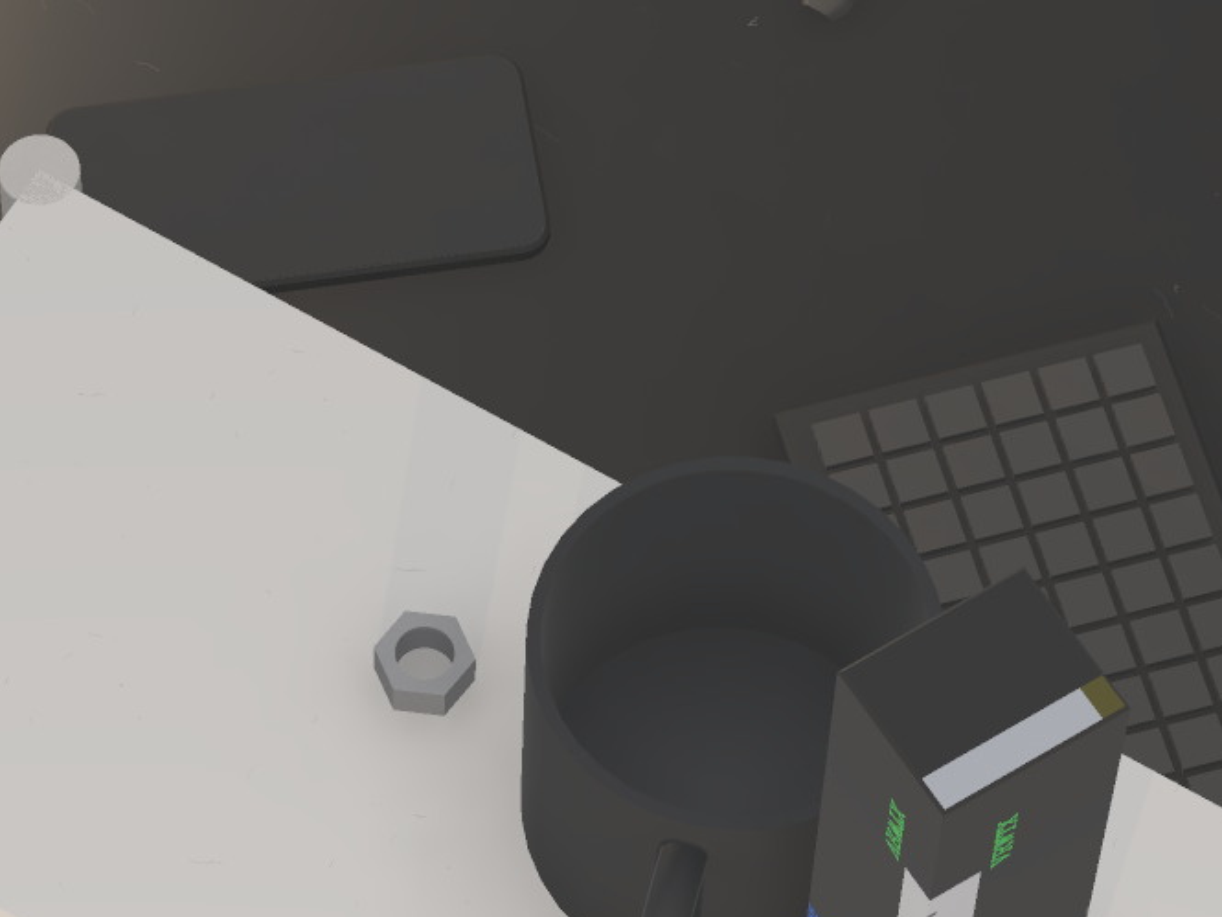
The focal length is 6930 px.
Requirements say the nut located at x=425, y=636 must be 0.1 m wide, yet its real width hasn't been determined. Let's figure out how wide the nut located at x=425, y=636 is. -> 0.02 m.
